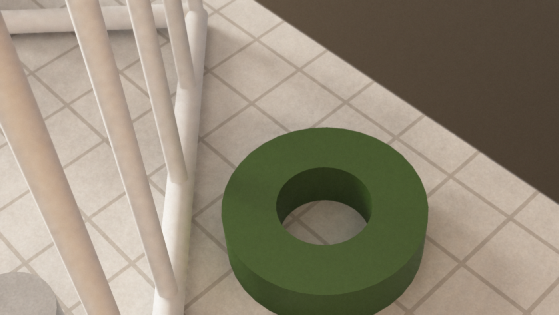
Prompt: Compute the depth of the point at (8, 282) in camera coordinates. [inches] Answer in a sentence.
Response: The point at (8, 282) sits 9.5 in from the camera.

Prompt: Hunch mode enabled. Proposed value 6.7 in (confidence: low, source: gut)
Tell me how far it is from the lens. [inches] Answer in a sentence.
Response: The range from the camera to the point at (8, 282) is 9.5 in.

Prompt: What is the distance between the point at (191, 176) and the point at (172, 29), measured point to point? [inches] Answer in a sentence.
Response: The distance from the point at (191, 176) to the point at (172, 29) is 2.1 in.

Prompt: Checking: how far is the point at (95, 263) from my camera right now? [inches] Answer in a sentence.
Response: The point at (95, 263) has a depth from the camera of 6.7 in.

